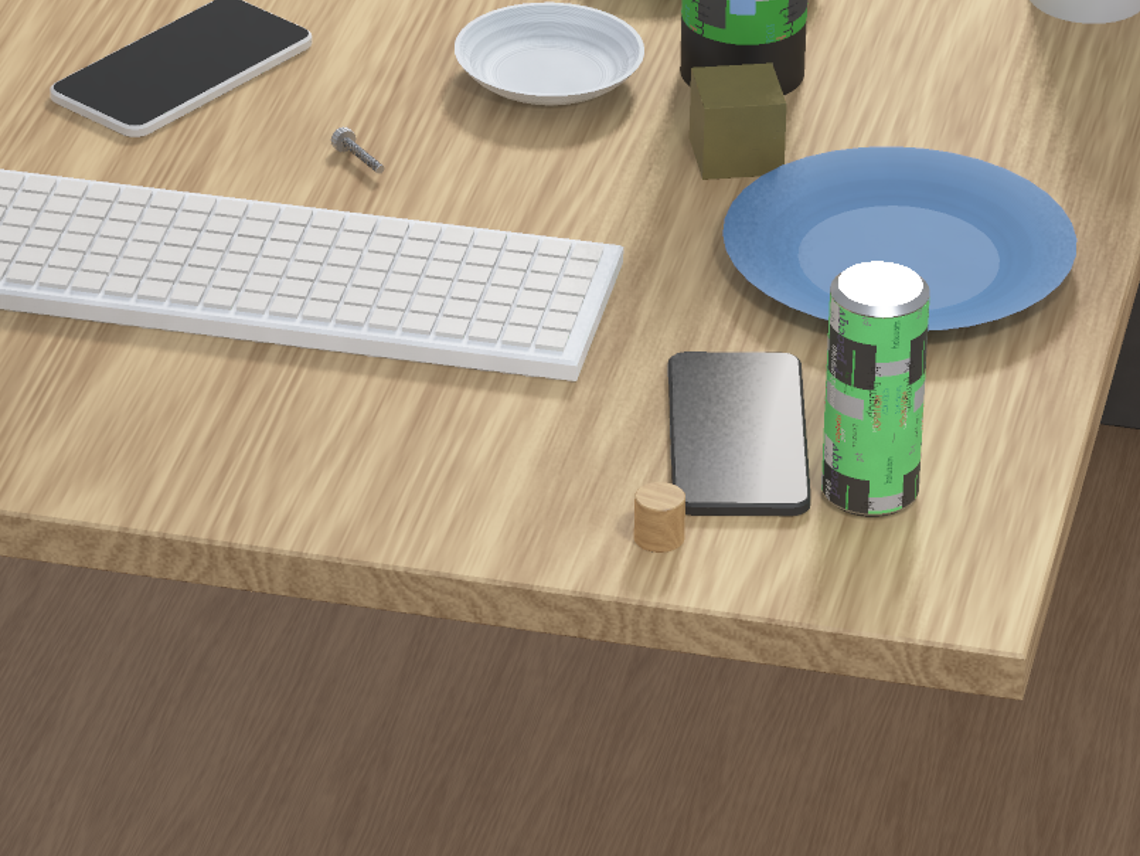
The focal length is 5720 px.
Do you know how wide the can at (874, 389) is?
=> Approx. 0.05 m.
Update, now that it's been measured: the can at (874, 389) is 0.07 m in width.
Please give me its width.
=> 0.07 m.
